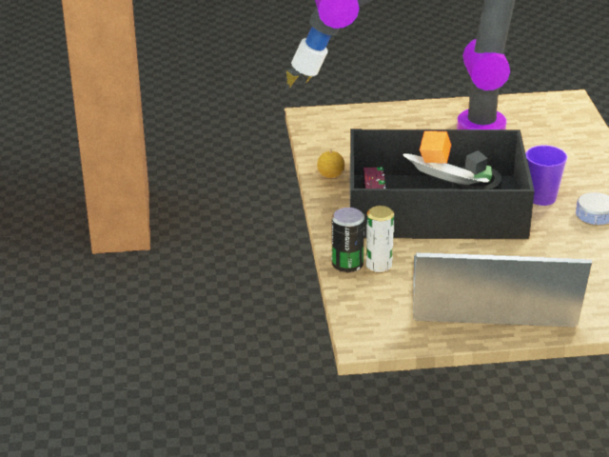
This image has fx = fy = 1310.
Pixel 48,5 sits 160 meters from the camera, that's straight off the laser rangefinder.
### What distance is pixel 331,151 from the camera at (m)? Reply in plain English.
I'd say 2.98 meters.

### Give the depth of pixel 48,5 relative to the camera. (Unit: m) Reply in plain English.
It looks closer to 5.67 meters, so I'd double-check that 160 meters.

